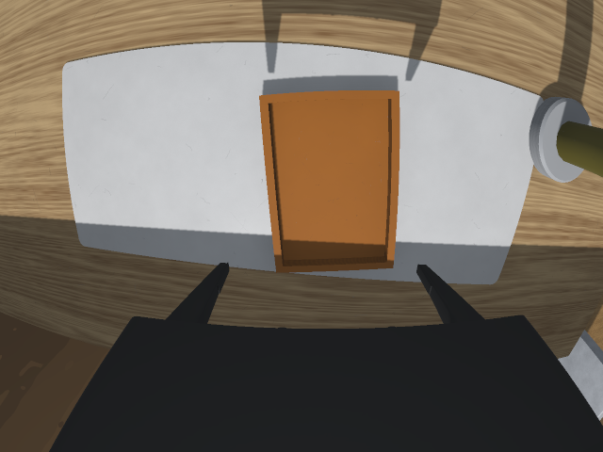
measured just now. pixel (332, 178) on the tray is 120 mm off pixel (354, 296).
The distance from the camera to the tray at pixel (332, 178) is 242 mm.
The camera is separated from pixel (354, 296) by 291 mm.
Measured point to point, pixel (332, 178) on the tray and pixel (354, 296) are 120 mm apart.
